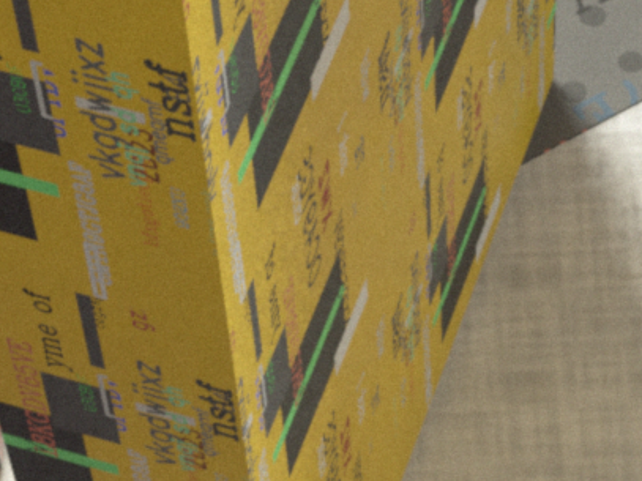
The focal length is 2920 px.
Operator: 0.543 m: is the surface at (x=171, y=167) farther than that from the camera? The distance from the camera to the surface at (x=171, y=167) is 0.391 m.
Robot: no
